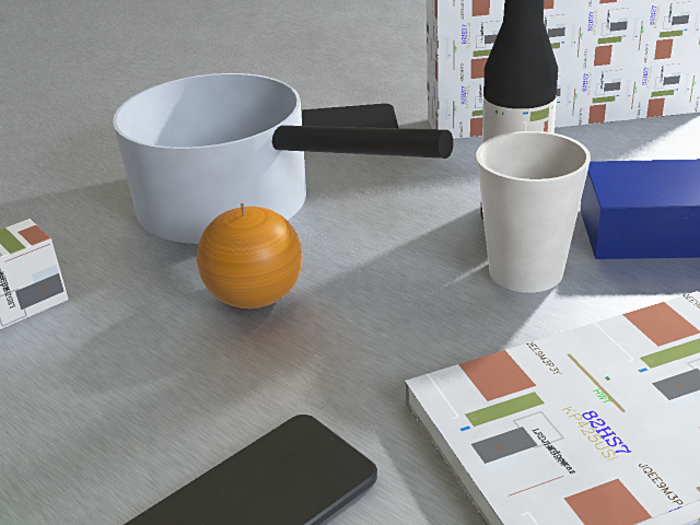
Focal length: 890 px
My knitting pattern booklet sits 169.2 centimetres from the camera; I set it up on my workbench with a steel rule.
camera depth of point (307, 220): 81.8 centimetres.
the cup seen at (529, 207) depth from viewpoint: 65 centimetres.
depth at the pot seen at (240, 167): 75.9 centimetres.
